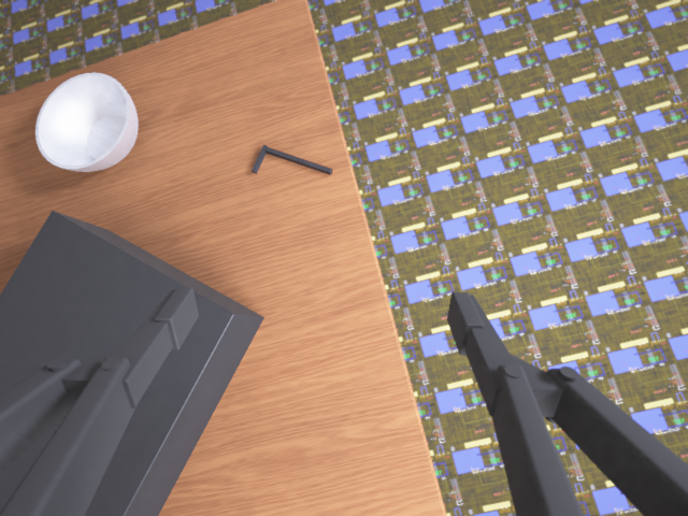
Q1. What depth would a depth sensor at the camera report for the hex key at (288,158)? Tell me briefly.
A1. 0.337 meters or so.

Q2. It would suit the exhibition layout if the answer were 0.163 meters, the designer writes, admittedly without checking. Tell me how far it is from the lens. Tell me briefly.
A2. Close to 0.337 meters.

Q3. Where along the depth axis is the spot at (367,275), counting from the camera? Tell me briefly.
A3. It's 0.312 meters away.

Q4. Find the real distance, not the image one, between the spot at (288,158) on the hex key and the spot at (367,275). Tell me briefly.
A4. Roughly 0.125 meters in a straight line.

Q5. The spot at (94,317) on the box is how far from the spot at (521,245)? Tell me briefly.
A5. 1.06 meters

